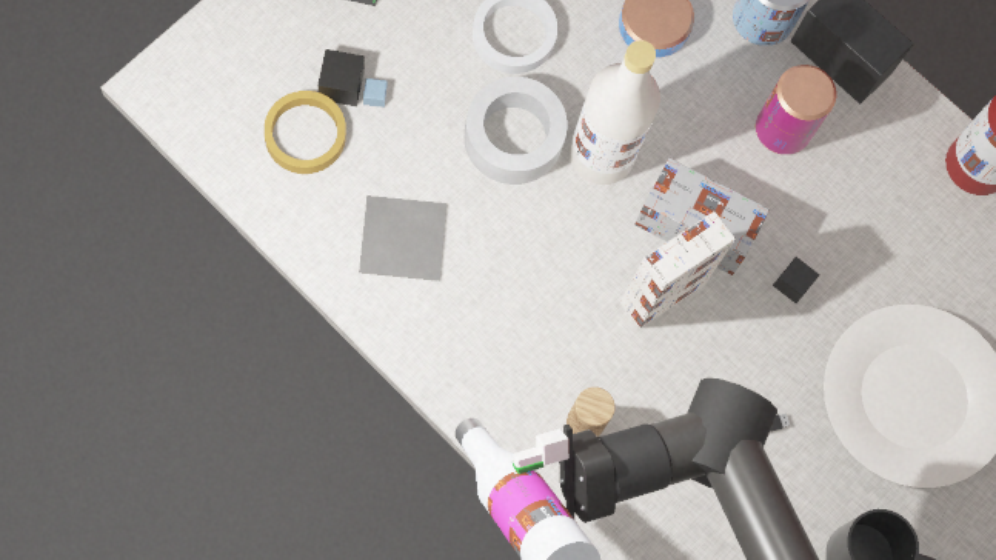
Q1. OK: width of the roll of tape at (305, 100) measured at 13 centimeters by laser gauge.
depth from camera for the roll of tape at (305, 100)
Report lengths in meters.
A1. around 3.03 meters

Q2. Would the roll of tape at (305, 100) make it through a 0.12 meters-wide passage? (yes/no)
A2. no

